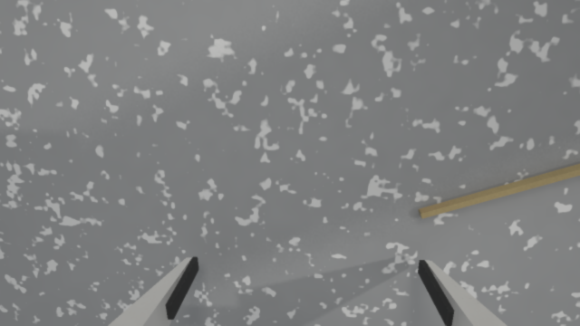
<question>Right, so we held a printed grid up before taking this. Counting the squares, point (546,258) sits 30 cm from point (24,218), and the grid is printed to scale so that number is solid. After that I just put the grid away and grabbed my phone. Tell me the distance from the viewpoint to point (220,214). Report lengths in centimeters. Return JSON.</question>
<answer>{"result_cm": 18.5}</answer>
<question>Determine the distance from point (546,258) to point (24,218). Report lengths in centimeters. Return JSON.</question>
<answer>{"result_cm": 30}</answer>
